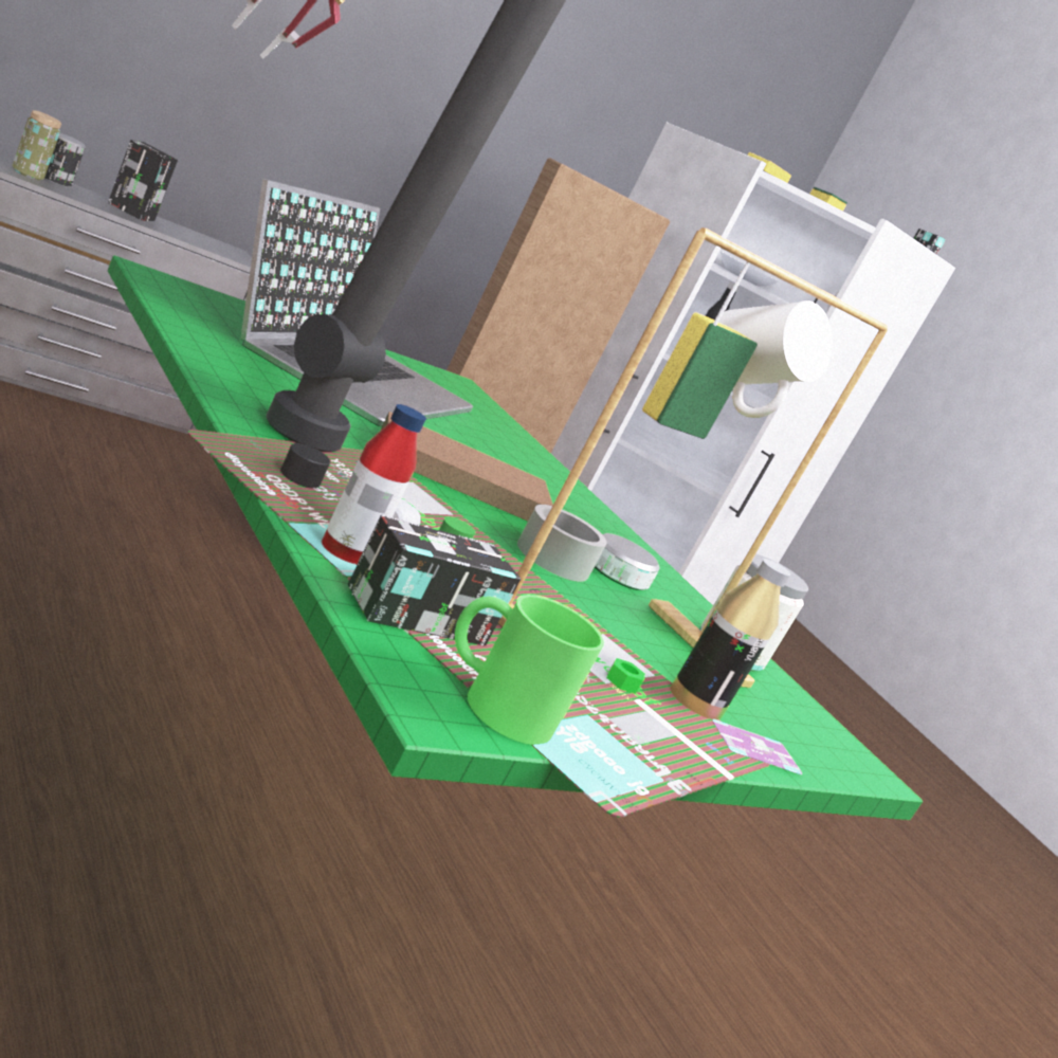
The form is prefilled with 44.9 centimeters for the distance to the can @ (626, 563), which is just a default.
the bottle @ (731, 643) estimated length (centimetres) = 16.7
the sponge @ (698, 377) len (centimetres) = 10.7
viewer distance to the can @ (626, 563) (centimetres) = 137.6
